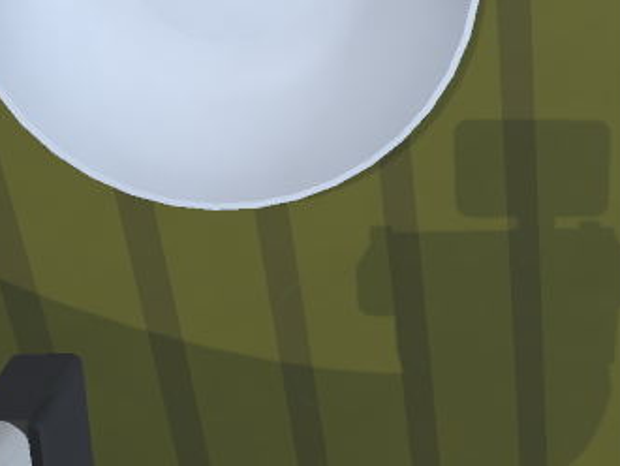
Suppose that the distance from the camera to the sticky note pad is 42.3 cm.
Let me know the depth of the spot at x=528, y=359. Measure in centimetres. Approx. 55.3 centimetres.
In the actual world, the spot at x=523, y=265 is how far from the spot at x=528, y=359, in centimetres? Approx. 5.7 centimetres.
